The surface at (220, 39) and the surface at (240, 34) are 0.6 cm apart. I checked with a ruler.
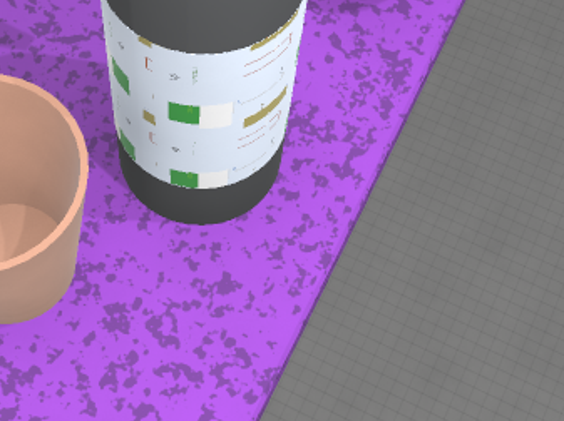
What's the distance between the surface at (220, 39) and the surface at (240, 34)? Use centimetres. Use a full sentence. In the real scene, the surface at (220, 39) and the surface at (240, 34) are separated by 0.6 cm, point to point.
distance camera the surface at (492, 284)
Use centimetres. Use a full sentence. The surface at (492, 284) sits 134 cm from the camera.
